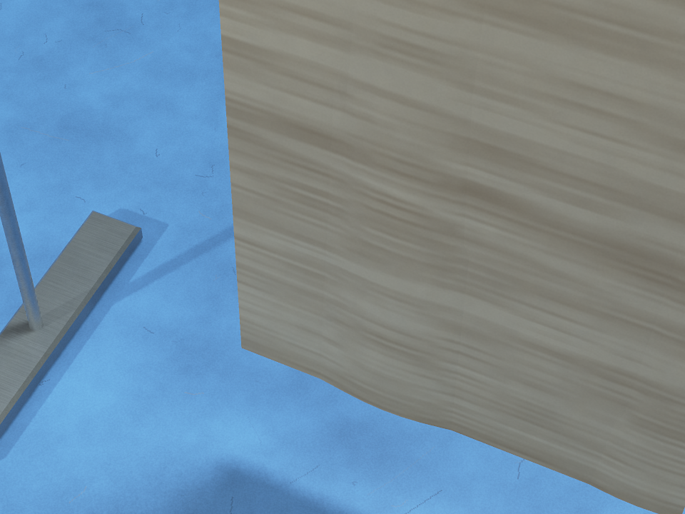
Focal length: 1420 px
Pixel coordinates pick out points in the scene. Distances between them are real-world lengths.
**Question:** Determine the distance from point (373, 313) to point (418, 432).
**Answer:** The distance is about 14.5 cm.

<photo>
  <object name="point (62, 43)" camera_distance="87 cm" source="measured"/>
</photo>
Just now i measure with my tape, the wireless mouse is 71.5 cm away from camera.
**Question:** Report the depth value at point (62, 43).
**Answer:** That's 87 cm.

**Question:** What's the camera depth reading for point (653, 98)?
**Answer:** Depth: 43 cm.

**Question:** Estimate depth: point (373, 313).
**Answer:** That's 56.4 cm.

